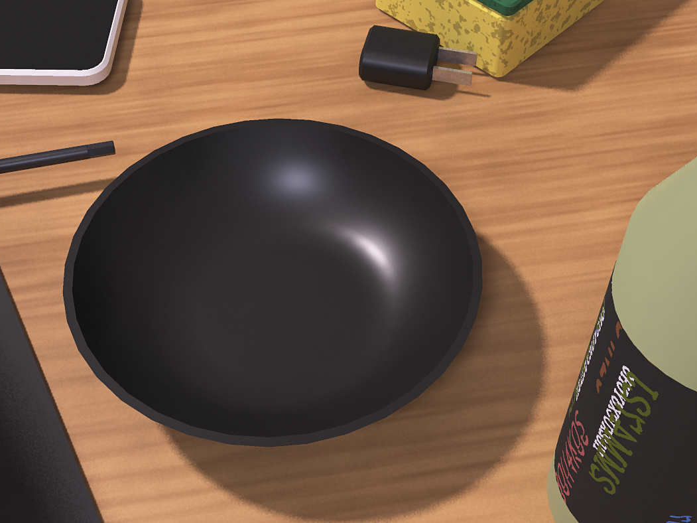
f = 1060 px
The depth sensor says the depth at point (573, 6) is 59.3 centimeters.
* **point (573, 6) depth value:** 59.3 centimeters
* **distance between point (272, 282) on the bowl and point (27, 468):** 13.3 centimeters
